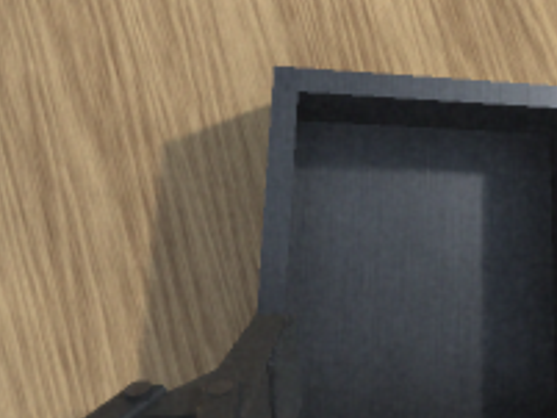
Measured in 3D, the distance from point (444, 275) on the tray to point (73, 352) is 11.3 cm.
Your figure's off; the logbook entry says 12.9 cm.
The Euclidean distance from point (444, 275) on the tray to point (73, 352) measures 12.9 cm.
